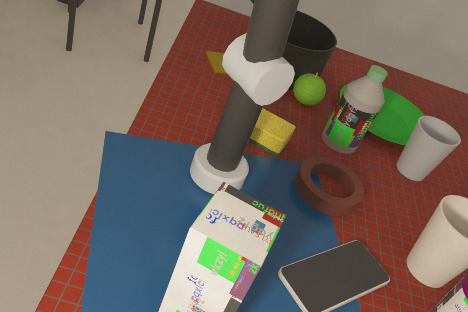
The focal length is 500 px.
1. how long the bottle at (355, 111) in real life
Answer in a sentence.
The longest visible dimension of the bottle at (355, 111) is 0.163 m.
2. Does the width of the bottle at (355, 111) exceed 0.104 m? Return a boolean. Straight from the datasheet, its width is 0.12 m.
True
